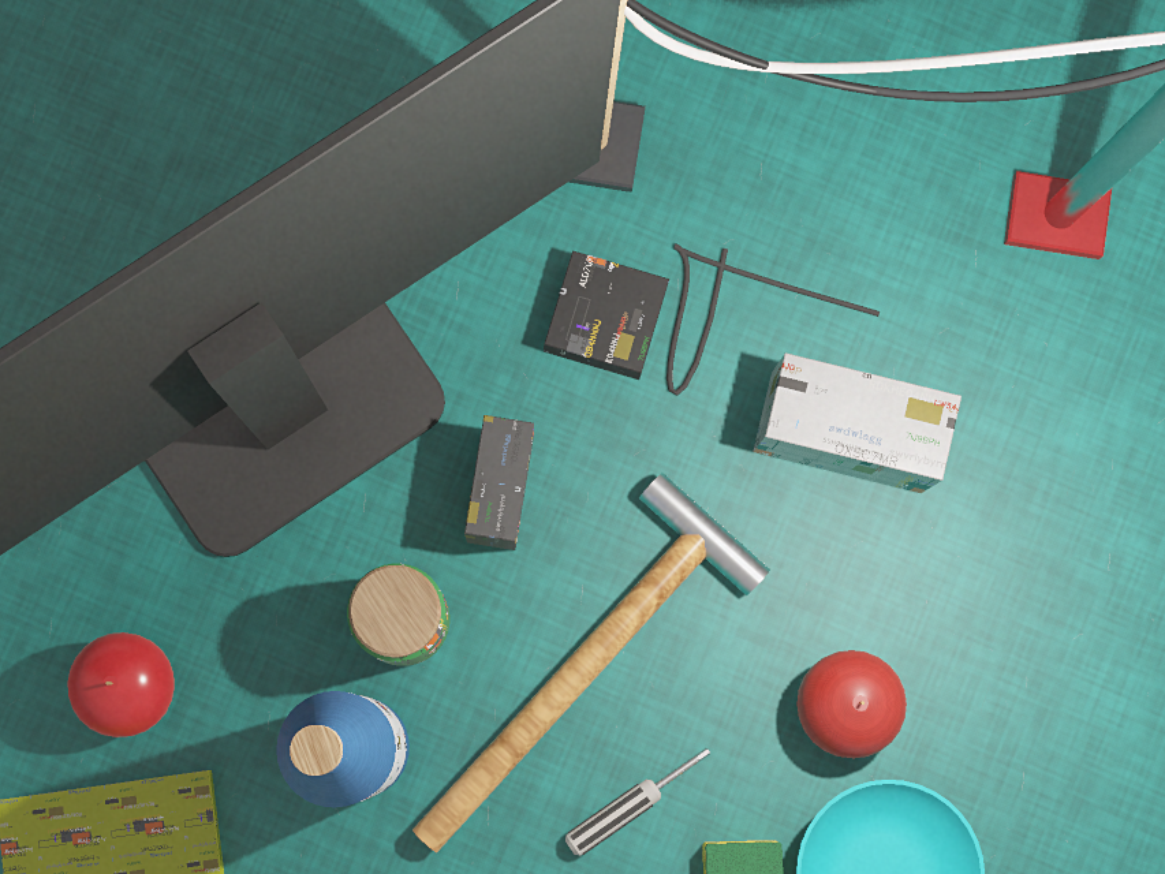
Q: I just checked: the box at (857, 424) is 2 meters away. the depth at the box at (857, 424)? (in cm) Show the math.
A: Depth ≈ 200.0 cm, as given
No estimate is needed, so the answer is 200.0 cm.
